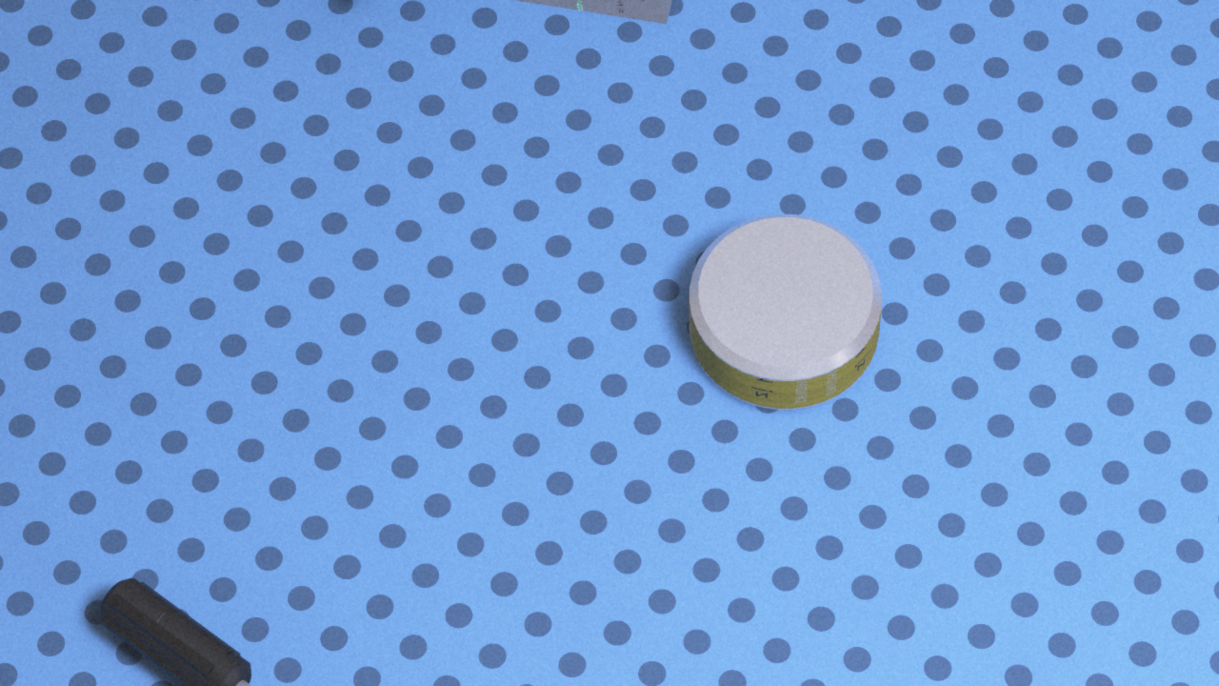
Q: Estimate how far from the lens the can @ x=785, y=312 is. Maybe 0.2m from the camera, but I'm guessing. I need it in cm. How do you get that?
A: True span ≈ 8.4 cm
Edges: (689, 312), (880, 312)
Span in the image = 880 − 689 = 191 px
Focal length ≈ 3860 px
Distance from the camera = focal length × true span ÷ span in the image = 3860 × 8.4 ÷ 191 = 169.8 cm
